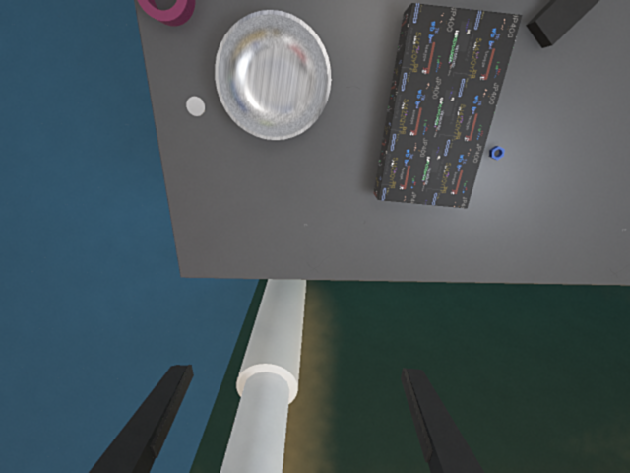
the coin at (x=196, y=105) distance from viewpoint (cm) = 33.1
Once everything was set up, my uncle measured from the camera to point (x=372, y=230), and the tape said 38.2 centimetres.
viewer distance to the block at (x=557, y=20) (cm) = 28.7
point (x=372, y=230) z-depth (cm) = 38.2
